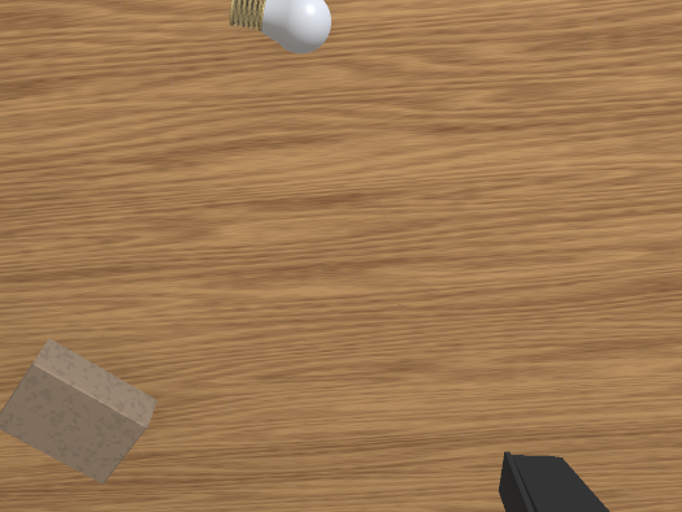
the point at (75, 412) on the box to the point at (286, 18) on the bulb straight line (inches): 9
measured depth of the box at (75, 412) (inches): 14
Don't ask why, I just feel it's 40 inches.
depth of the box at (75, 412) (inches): 14
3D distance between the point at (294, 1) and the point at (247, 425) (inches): 9
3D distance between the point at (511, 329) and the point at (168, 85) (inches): 8
